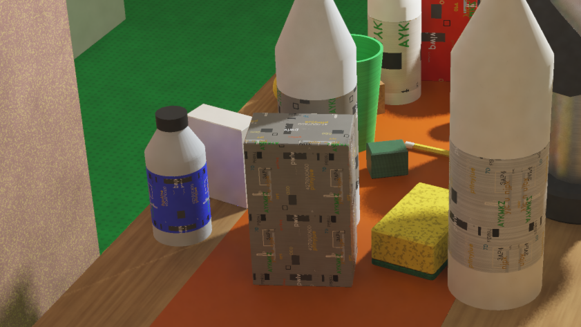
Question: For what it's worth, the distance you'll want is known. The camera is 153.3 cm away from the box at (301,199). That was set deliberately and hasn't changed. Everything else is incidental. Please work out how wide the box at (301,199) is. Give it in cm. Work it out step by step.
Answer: Depth = 153.3 cm, as given
Edge pixels: (247, 201), (356, 198)
Size in the image = √((356 − 247)² + (201 − 198)²) = 109 px
Focal length ≈ 1410 px
Actual size = depth × size in the image ÷ focal length = 153.3 × 109 ÷ 1410 = 11.9 cm
